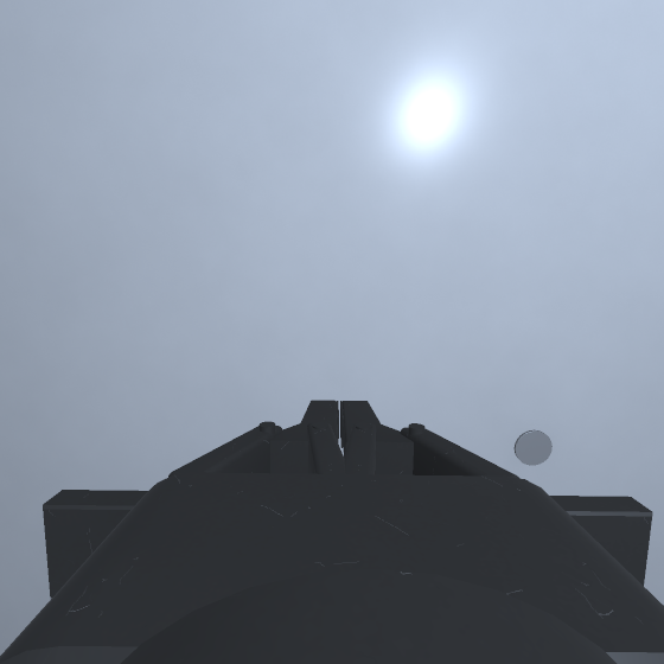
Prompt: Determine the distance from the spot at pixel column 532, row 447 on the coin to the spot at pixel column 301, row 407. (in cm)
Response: 15

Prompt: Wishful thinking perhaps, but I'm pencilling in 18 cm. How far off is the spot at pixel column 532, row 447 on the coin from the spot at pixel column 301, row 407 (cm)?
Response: 15

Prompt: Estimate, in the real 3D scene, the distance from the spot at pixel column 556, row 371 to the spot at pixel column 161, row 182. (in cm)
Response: 27

